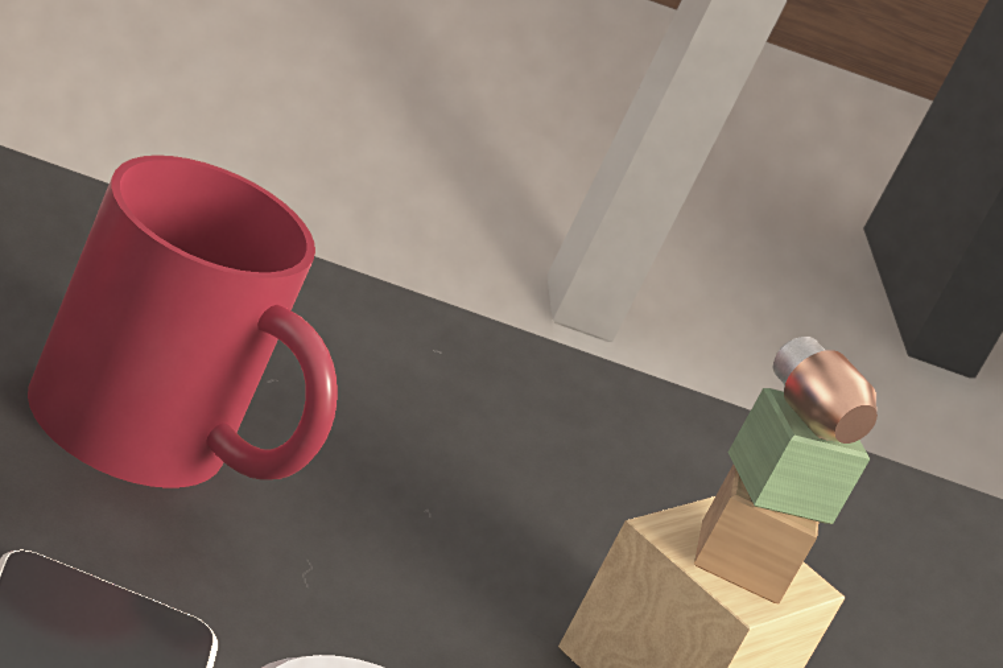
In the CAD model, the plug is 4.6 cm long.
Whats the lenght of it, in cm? 4.6 cm.
